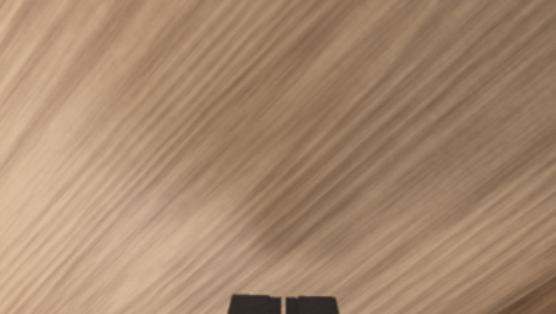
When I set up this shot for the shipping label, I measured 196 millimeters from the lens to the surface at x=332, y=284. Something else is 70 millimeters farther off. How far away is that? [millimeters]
266
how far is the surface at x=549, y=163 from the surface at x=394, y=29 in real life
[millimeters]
63
